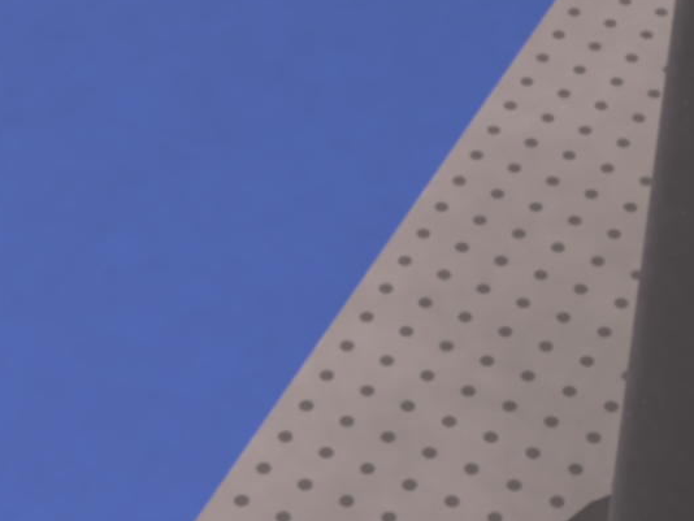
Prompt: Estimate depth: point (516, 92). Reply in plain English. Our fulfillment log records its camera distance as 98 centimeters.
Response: The depth is 98 centimeters.

